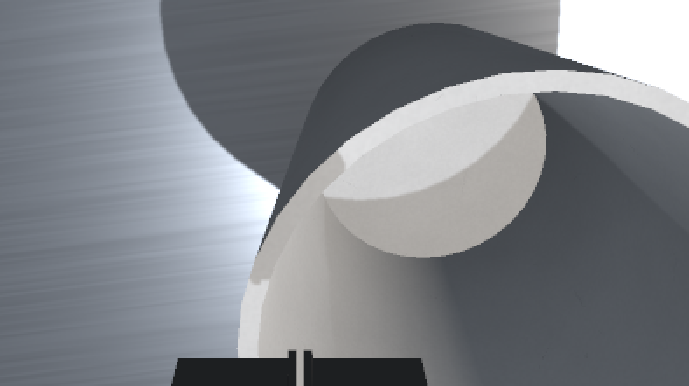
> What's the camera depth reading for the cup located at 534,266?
~210 mm
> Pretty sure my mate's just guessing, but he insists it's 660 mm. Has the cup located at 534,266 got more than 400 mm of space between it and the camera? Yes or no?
No
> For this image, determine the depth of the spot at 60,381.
~237 mm
